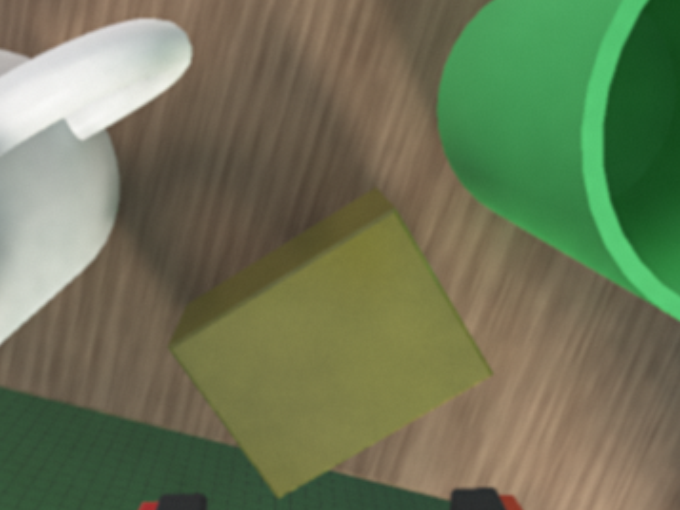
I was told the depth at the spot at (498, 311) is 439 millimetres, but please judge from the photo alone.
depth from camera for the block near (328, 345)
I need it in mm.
About 179 millimetres
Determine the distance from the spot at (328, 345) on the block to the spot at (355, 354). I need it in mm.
About 7 millimetres
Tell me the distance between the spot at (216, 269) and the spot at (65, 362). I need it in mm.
About 55 millimetres
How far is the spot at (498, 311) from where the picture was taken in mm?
About 222 millimetres
